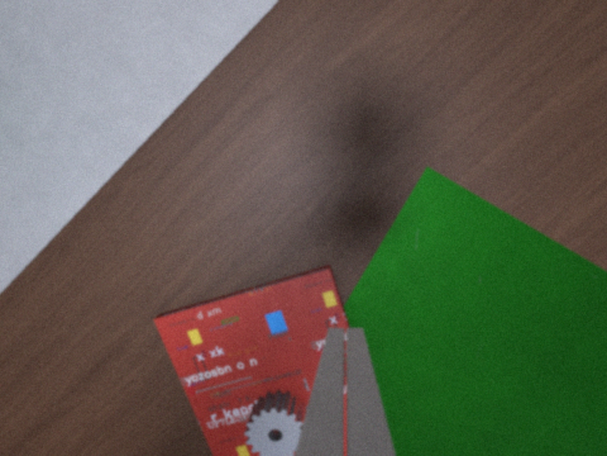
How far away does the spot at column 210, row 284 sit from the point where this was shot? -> Roughly 29 cm.
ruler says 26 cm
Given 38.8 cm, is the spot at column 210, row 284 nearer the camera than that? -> Yes.
